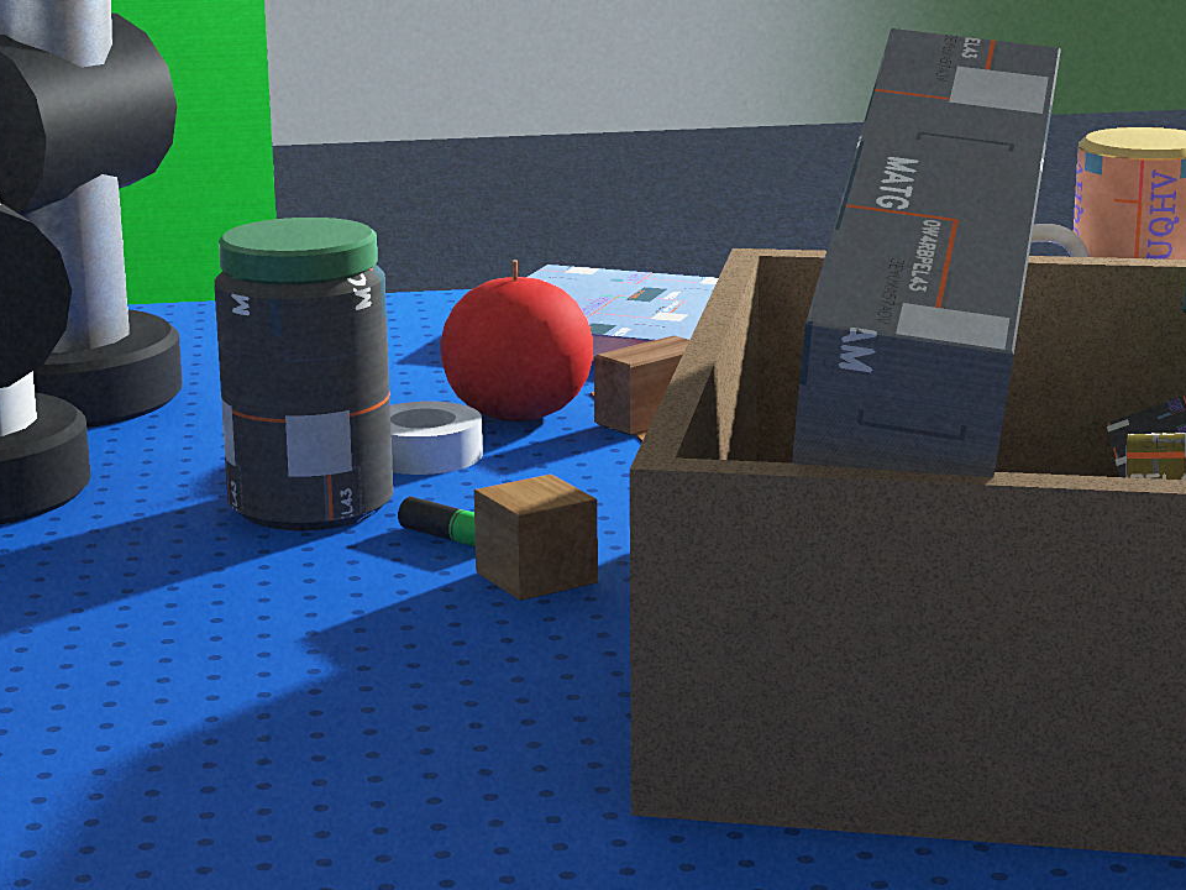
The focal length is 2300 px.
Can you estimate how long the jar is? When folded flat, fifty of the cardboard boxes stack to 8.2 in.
5.5 in end to end.
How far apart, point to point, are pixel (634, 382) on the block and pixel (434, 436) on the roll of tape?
About 4.3 in.
